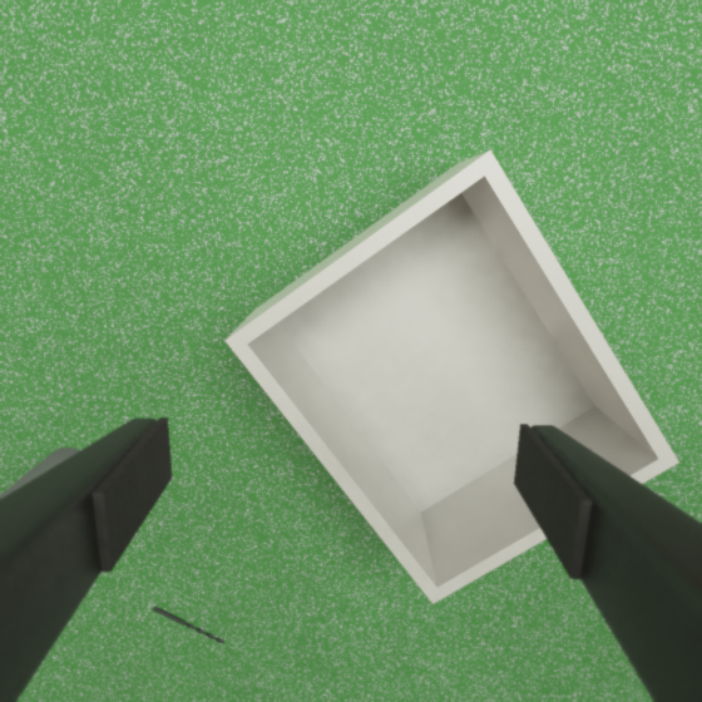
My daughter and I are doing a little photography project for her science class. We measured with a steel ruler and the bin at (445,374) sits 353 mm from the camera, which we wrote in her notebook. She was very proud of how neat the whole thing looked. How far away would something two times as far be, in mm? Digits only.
706
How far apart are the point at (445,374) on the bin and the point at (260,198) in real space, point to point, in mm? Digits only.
161
